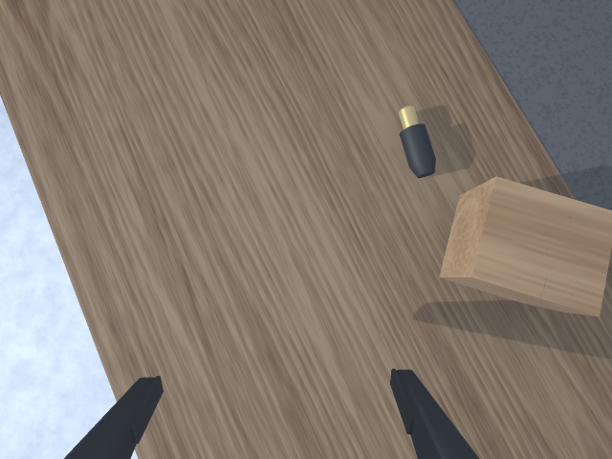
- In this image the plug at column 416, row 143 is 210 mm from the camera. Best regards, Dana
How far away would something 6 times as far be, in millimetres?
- 1260 mm
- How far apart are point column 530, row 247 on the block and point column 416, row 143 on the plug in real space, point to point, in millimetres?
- 88 mm
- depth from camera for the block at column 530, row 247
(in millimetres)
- 174 mm
